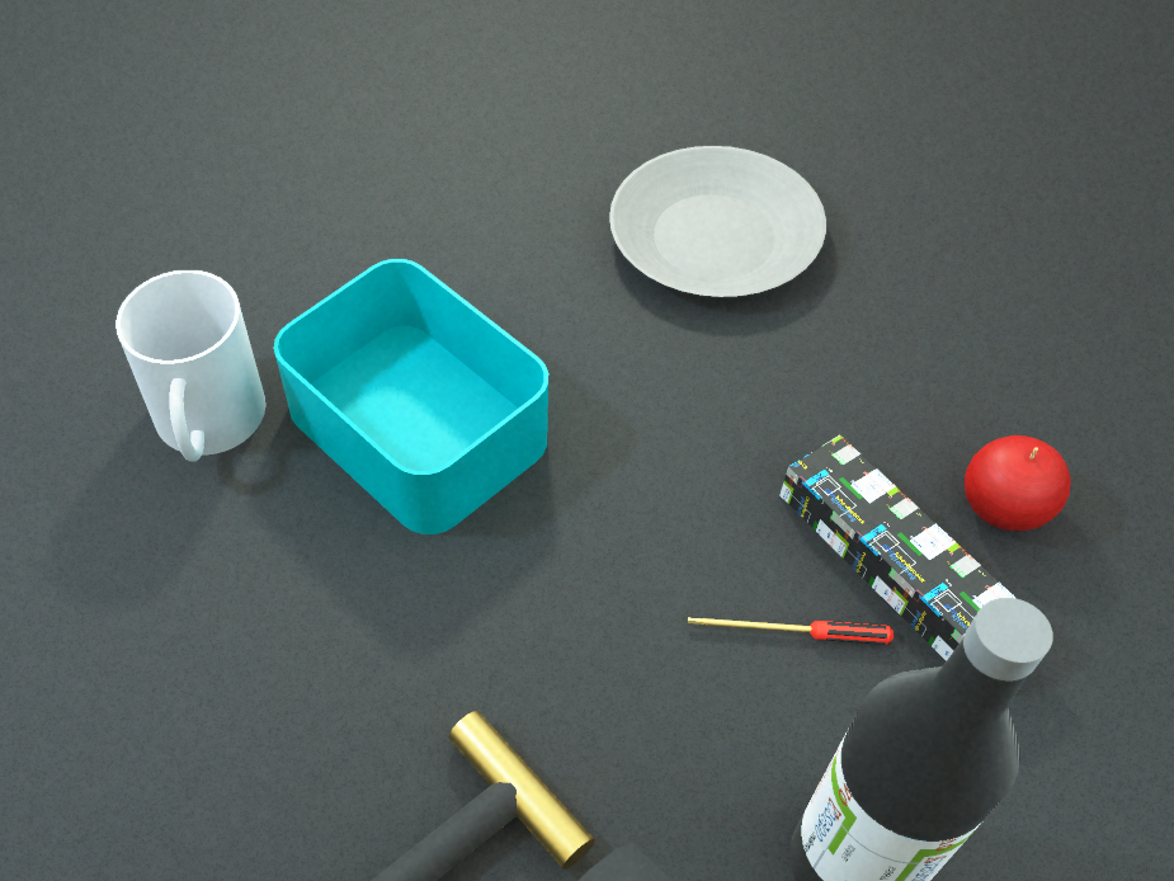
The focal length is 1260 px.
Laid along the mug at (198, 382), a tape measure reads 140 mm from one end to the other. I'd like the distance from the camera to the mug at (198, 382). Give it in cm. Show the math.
Real size ≈ 14.0 cm (as stated)
Opposite edges: (160, 274), (230, 449)
Apparent size = √((230 − 160)² + (449 − 274)²) = 188 px
Depth = focal length × real size ÷ apparent size = 1260 × 14.0 ÷ 188 = 93.8 cm
